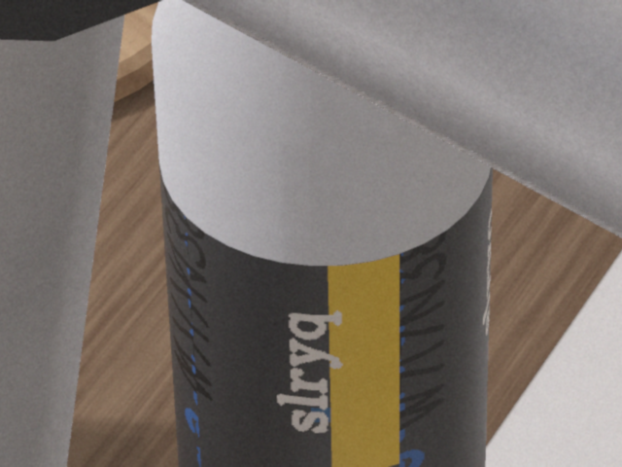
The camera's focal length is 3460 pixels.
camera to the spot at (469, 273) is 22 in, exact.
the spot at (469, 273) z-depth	22 in.
